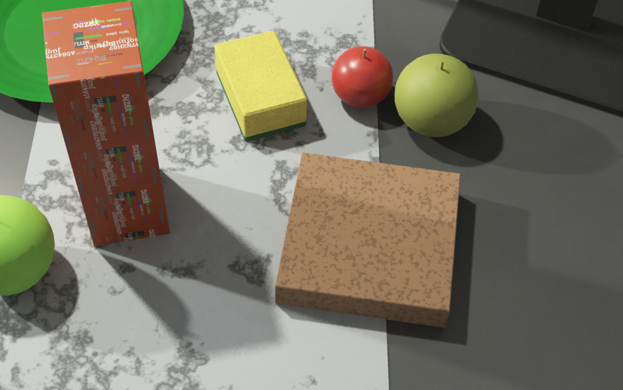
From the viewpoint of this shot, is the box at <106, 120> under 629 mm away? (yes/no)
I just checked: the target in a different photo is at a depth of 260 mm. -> no
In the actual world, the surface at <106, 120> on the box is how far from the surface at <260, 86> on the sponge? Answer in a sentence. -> It's about 223 mm.
